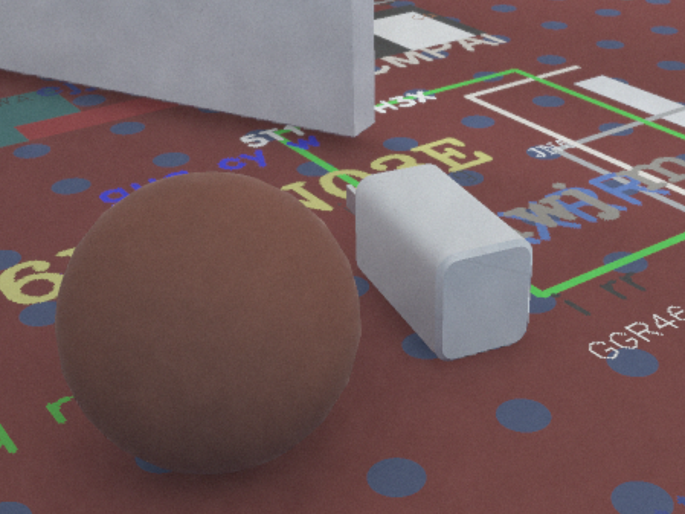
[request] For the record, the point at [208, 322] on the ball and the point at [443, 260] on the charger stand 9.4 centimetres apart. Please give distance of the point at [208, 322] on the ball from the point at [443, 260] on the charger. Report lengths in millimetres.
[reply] The answer is 94 millimetres.
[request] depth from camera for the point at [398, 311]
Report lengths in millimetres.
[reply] It's 360 millimetres away.
